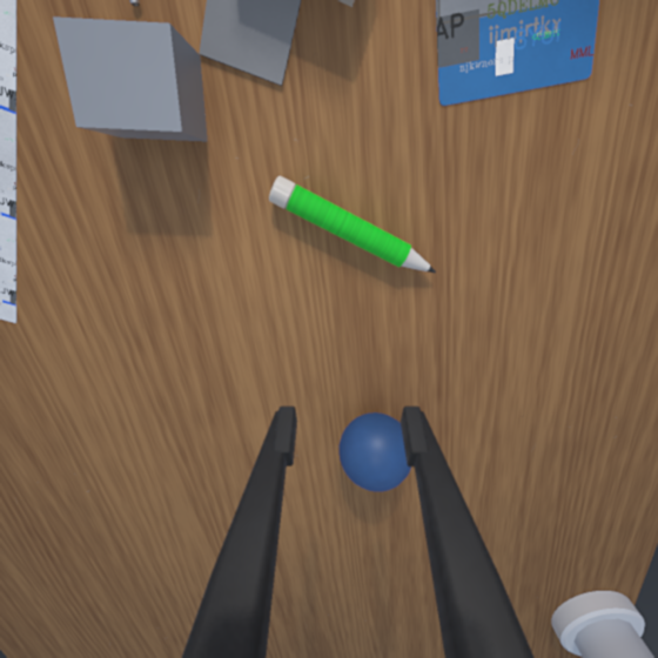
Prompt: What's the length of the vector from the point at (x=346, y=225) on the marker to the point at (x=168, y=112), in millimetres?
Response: around 107 mm

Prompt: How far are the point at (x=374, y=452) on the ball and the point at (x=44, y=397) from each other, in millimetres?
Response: around 263 mm

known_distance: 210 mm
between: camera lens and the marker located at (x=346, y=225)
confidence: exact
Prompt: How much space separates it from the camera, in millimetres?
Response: 210 mm

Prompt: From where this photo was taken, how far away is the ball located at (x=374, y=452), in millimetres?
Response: around 236 mm

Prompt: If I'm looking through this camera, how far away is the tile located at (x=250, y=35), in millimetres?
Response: around 184 mm

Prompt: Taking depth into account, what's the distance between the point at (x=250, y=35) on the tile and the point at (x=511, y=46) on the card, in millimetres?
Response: around 143 mm

